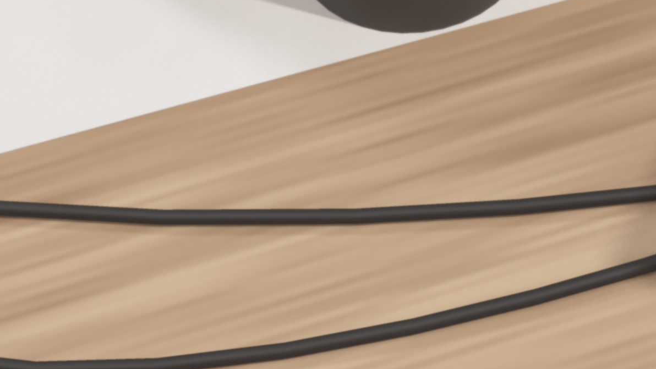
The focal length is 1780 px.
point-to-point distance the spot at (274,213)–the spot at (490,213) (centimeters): 5
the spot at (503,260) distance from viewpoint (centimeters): 40.5
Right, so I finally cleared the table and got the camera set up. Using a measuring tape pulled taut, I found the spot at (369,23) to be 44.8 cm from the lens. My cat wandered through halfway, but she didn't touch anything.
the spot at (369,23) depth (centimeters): 44.8
